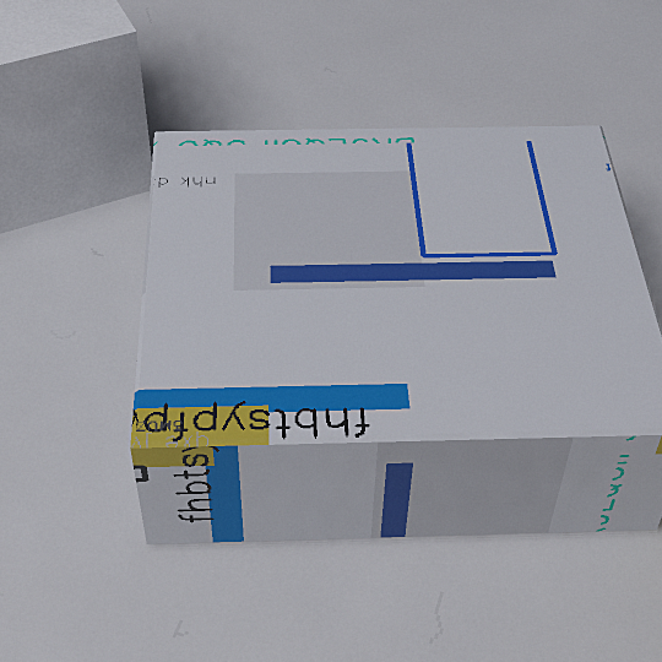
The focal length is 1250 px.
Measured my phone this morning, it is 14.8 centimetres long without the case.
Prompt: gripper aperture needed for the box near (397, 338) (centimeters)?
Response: 9 centimetres

